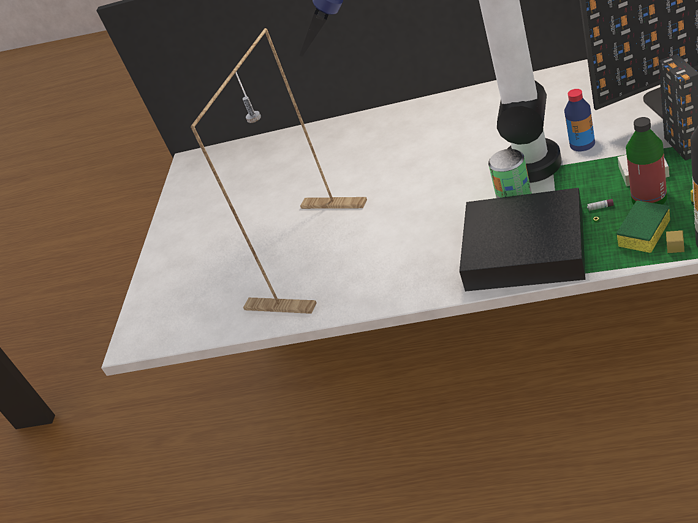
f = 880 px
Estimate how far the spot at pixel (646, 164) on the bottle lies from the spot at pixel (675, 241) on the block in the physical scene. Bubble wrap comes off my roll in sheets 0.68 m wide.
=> 0.16 m.
